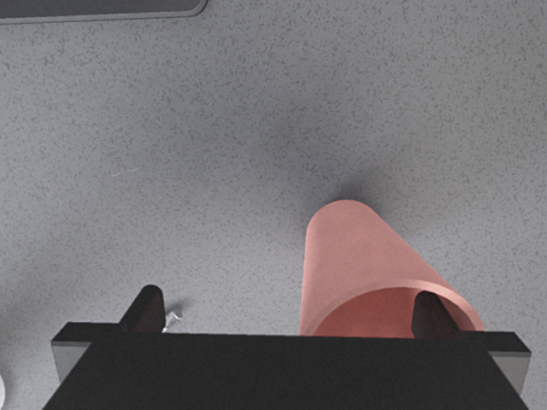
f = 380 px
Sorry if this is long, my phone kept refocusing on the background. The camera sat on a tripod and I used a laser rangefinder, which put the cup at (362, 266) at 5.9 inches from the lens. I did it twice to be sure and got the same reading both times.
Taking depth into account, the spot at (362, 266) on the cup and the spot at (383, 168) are 4.3 inches apart.
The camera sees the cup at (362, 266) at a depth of 5.9 inches.
